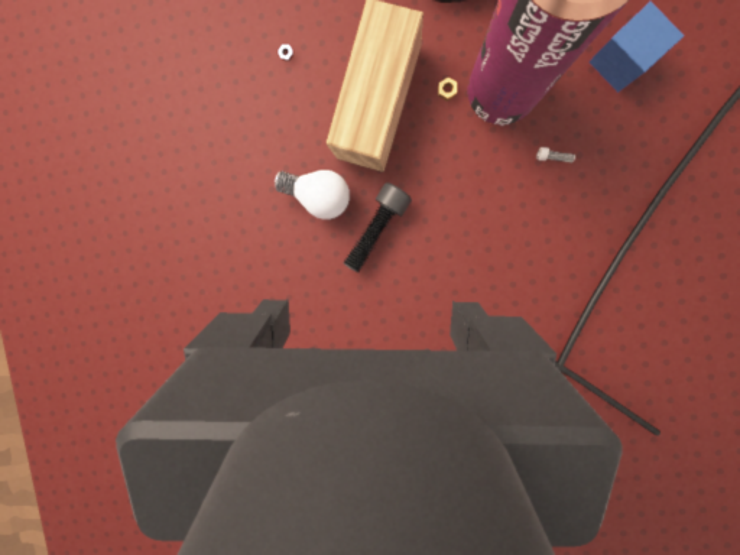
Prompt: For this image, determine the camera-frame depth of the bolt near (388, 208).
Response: 27 cm

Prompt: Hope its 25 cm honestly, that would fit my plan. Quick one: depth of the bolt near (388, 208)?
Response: 27 cm

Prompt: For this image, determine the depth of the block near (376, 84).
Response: 24 cm

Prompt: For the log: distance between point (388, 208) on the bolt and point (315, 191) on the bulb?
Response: 6 cm

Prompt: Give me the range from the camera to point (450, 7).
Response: 28 cm

